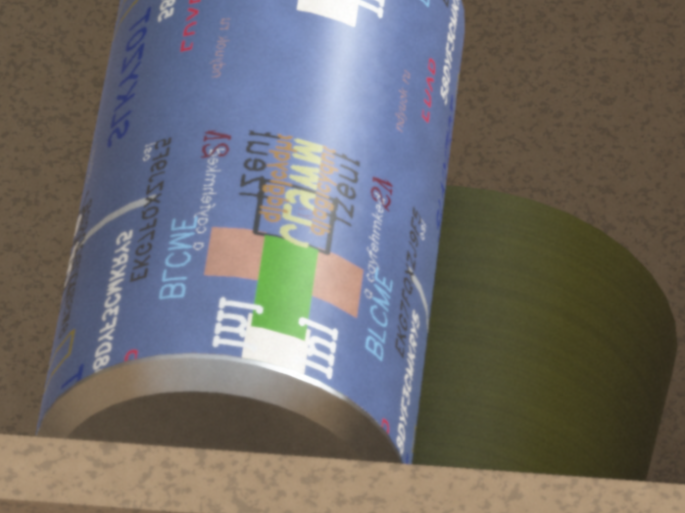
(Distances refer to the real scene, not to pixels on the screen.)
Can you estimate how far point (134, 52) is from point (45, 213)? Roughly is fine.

Just about 16cm.

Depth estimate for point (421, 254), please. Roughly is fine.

Close to 79cm.

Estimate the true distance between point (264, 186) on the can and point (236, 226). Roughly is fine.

It comes to 1cm.

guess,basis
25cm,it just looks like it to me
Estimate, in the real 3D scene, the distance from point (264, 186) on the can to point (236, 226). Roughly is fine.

Roughly 1cm in a straight line.

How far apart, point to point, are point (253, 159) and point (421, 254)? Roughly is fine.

approx 4cm

